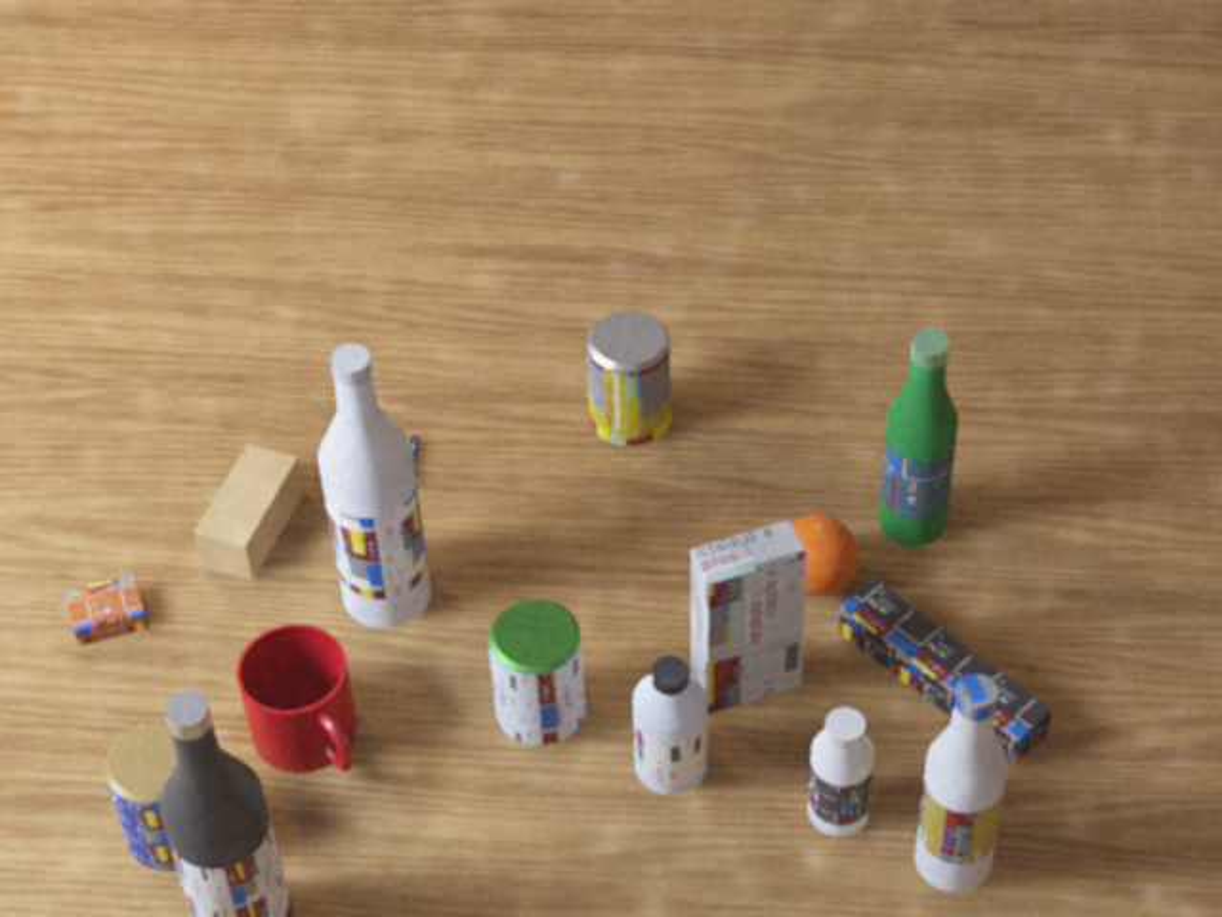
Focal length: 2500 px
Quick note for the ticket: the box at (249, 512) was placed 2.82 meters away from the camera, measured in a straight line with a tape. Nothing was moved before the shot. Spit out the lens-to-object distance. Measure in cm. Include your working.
Distance = 282.0 cm (your figure)
No estimate is needed, so the answer is 282.0 cm.
